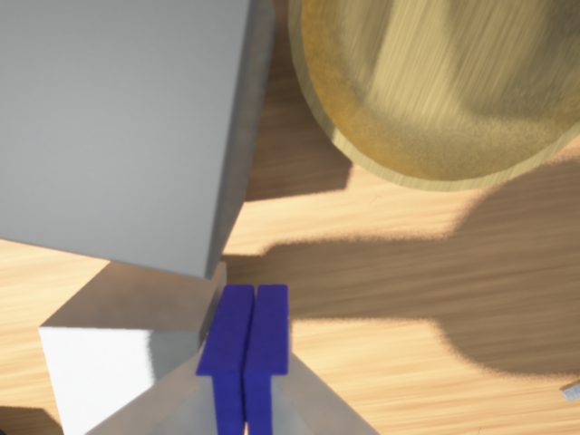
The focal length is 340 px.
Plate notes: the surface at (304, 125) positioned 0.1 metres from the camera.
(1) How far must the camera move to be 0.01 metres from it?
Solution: 0.09 metres
